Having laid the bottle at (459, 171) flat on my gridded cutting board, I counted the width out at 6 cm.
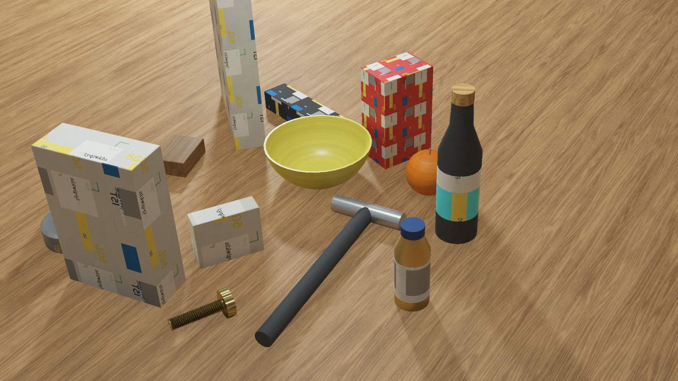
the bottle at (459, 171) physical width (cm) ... 6
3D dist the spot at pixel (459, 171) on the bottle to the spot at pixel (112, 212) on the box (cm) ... 46
